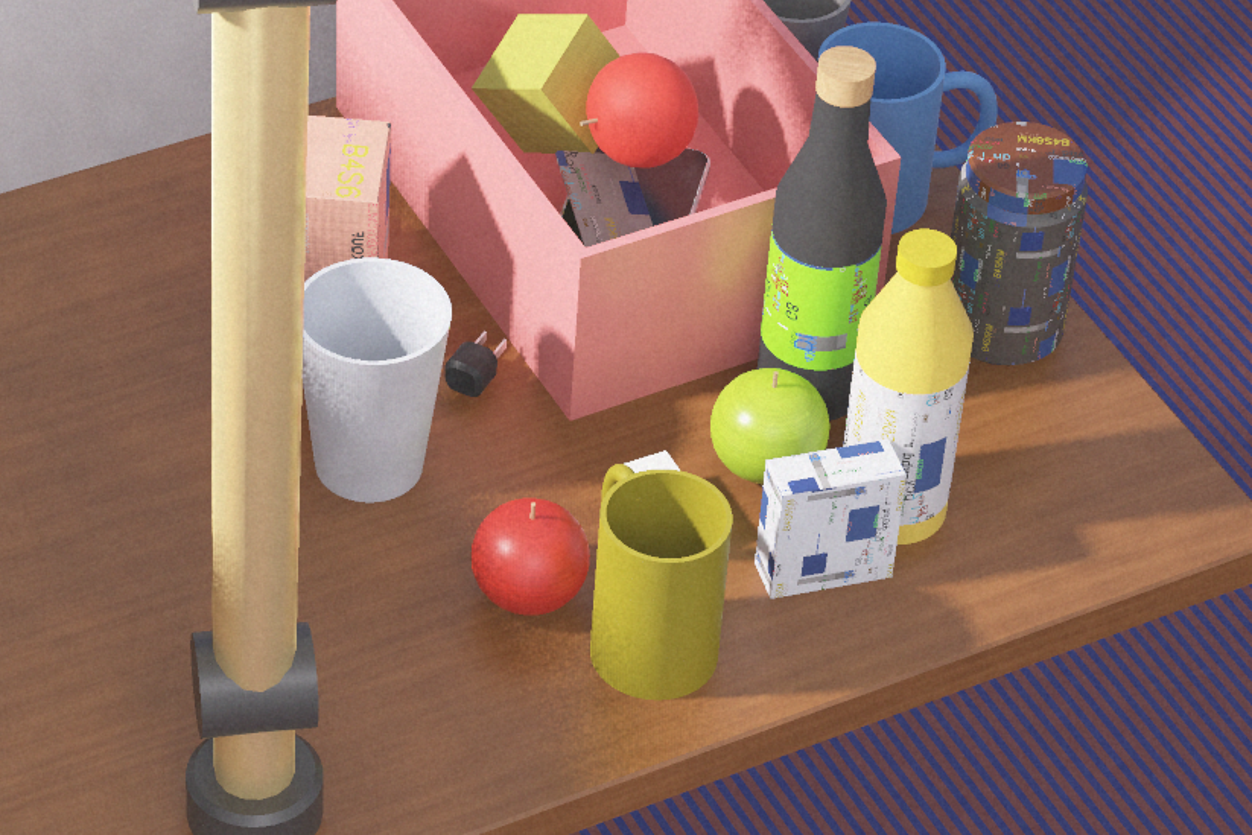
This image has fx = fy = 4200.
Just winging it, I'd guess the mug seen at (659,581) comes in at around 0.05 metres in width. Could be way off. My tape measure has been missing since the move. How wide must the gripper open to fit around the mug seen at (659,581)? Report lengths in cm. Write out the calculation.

Depth ≈ 213.4 cm
Edges: (595, 578), (724, 588)
Size in the image = √((724 - 595)² + (588 - 578)²) = 129 px
Real size = depth × size in the image / focal length = 213.4 × 129 / 4200 = 6.6 cm
